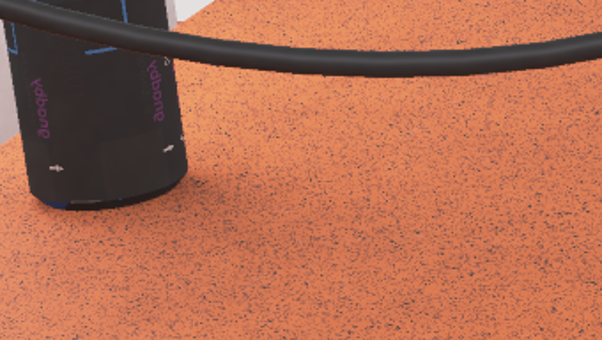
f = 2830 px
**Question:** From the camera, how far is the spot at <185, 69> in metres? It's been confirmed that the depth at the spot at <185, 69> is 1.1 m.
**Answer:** The stated value is 1.1 m.

